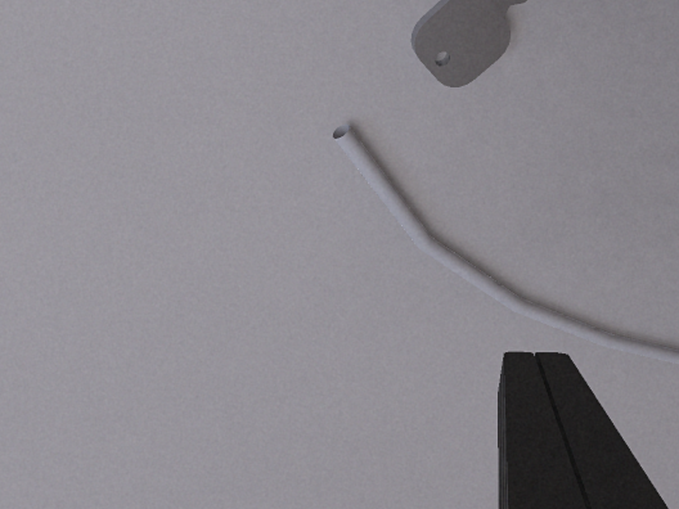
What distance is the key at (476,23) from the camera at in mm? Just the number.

190

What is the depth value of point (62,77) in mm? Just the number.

182

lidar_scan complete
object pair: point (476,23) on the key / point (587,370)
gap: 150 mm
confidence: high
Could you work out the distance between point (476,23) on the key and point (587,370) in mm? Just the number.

150

